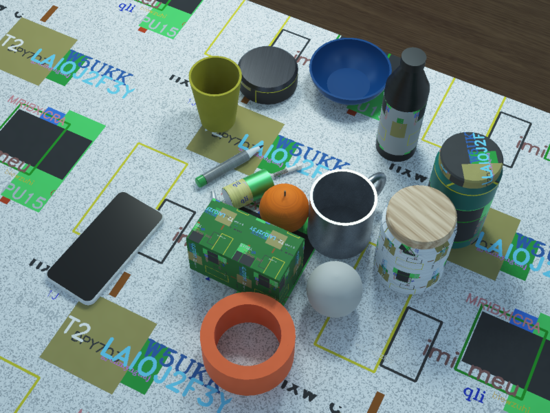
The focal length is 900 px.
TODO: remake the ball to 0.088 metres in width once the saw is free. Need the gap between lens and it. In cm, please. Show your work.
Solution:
Real size ≈ 6.5 cm
Opposite edges: (306, 289), (362, 289)
Size in the image = 362 - 306 = 56 px
Depth = focal length × real size / size in the image = 900 × 6.5 / 56 = 104.5 cm
